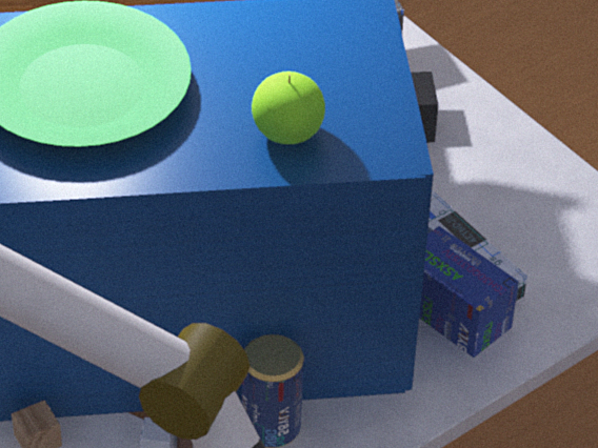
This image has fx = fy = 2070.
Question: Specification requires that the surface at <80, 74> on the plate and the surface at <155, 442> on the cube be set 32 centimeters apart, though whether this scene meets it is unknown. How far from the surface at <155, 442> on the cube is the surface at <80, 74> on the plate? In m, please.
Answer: 0.41

